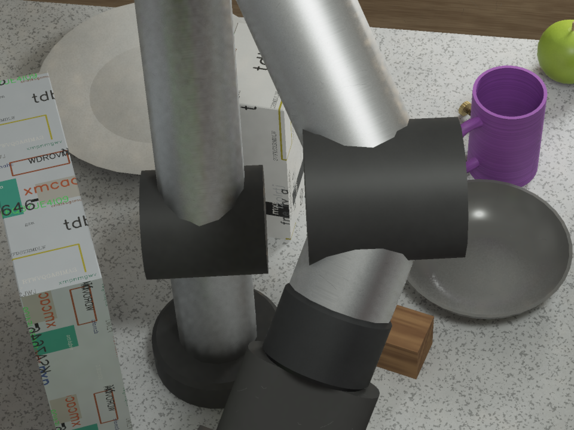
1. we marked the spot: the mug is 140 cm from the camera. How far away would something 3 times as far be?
420 cm
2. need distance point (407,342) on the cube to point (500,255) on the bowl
15 cm
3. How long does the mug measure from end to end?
10 cm
